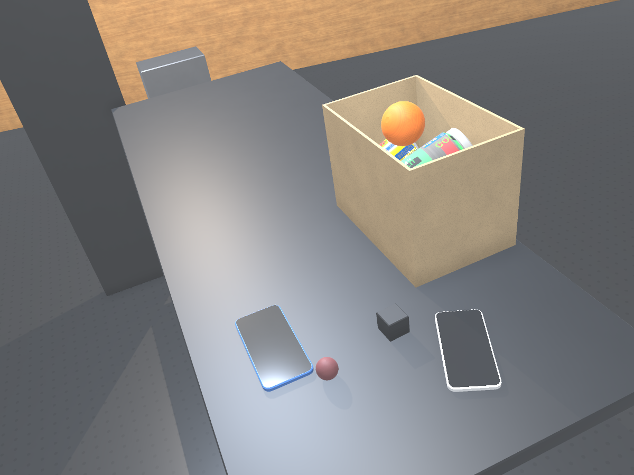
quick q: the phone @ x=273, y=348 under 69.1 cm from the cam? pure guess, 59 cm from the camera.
no
